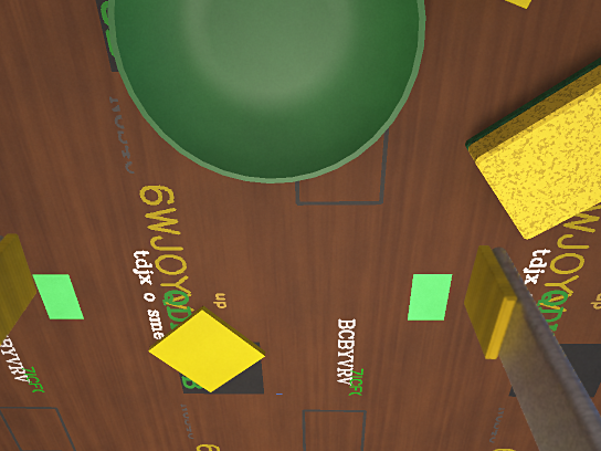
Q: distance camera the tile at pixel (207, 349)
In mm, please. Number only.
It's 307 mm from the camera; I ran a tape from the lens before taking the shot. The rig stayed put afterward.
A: 307
